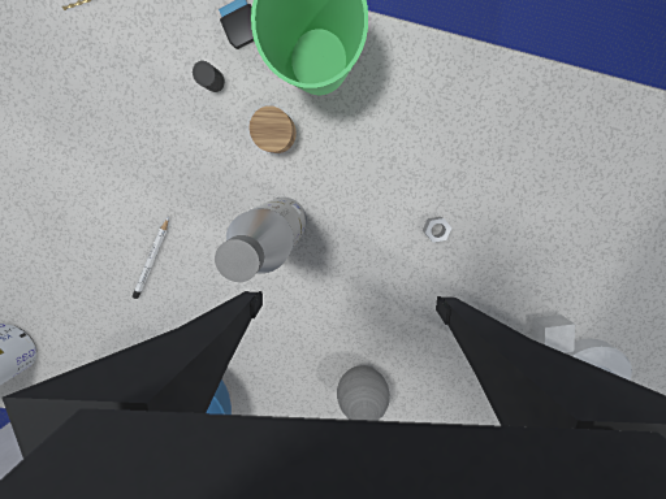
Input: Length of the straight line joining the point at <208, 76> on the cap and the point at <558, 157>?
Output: Just about 374 millimeters.
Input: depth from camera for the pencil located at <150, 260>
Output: It's about 358 millimeters away.
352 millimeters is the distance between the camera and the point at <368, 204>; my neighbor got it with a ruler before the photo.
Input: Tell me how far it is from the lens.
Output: The camera is 352 millimeters from the point at <368, 204>.
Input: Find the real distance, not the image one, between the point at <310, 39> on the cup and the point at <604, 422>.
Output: 362 millimeters
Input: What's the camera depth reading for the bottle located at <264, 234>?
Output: It's 225 millimeters away.
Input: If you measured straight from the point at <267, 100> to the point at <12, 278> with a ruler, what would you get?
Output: 426 millimeters
